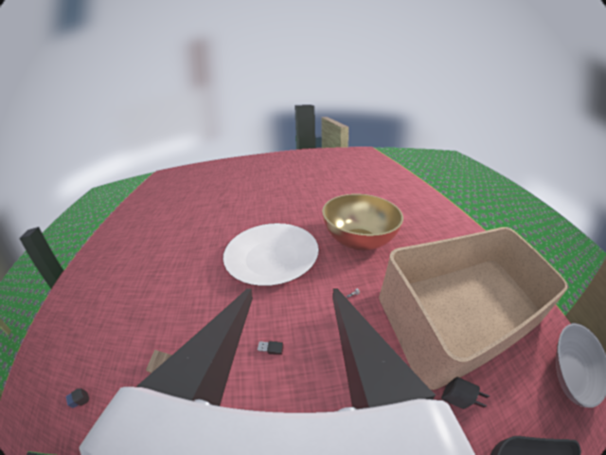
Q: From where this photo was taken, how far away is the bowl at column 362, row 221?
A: I'd say 468 millimeters.
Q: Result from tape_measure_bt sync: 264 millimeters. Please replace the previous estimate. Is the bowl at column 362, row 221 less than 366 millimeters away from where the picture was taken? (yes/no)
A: Yes.
